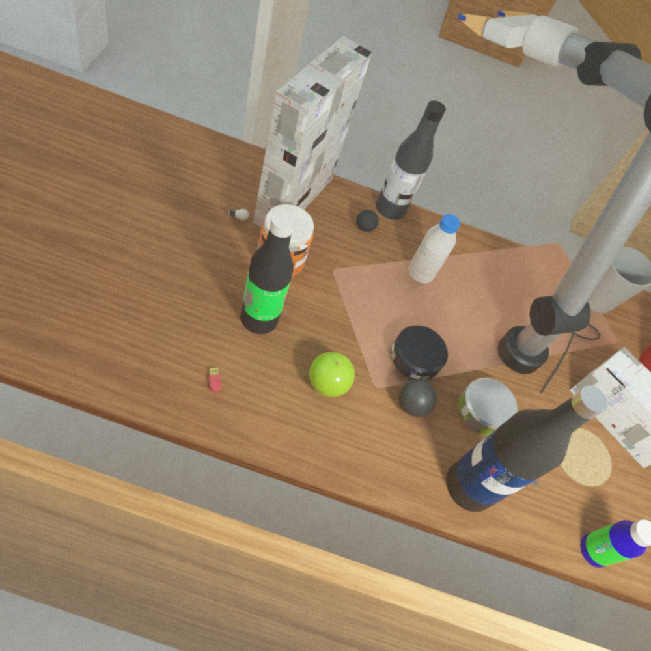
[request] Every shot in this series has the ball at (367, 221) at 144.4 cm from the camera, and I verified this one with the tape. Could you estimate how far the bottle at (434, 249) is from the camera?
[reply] About 134 cm.
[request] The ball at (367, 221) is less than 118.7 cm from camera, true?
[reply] No.
